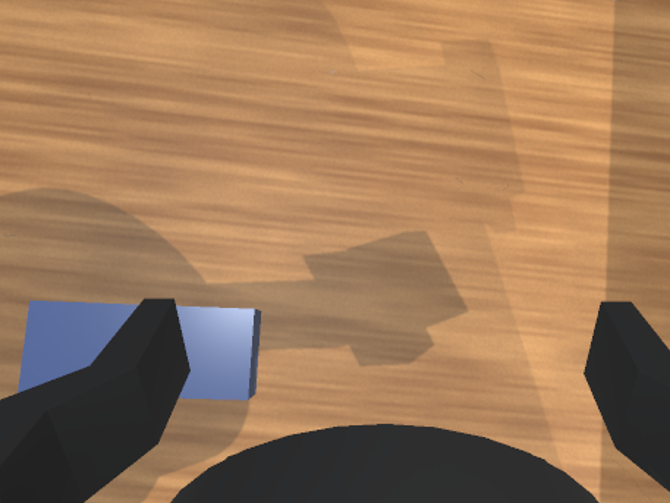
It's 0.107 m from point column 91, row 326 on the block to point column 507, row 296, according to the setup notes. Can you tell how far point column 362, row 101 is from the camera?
0.162 m
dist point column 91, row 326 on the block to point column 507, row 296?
0.107 m
